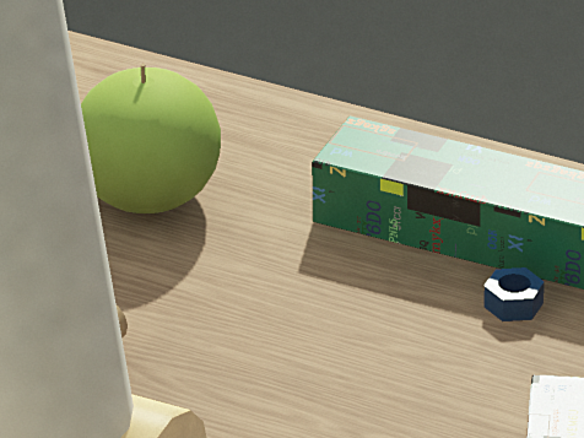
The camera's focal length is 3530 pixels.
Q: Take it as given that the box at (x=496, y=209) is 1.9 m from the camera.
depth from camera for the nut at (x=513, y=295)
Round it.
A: 1.9 m
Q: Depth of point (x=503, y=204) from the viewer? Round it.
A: 1.9 m
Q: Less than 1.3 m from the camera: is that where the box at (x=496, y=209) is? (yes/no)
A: no
